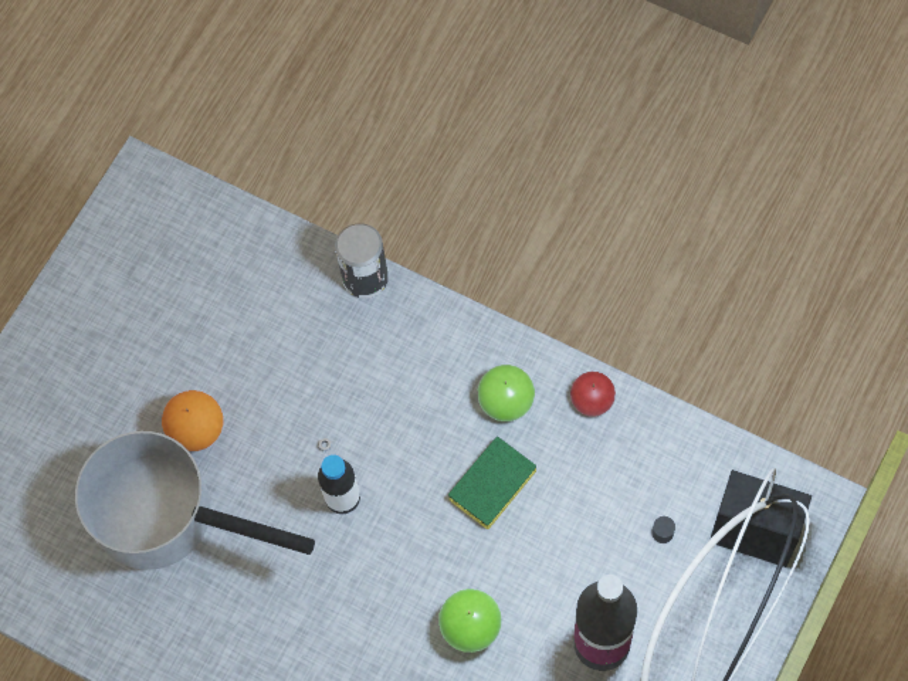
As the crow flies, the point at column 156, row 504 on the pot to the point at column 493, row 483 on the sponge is 0.5m.
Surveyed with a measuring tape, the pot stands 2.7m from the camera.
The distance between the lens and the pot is 2.7m.
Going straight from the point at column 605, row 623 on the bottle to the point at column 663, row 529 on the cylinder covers 0.3m.
